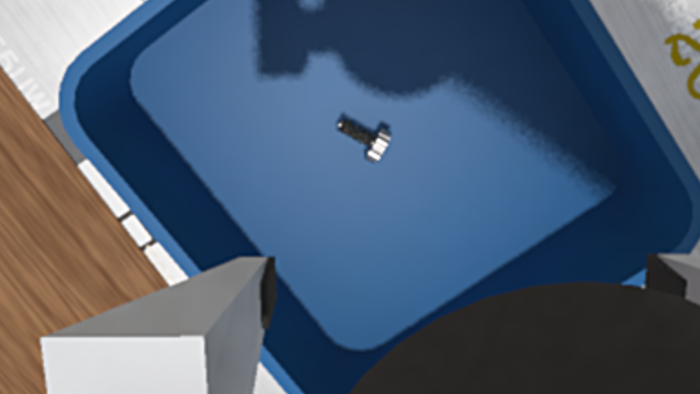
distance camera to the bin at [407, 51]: 13.9 inches
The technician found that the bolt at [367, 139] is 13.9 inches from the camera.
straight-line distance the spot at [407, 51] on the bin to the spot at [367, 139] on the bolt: 2 inches
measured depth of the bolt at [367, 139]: 13.9 inches
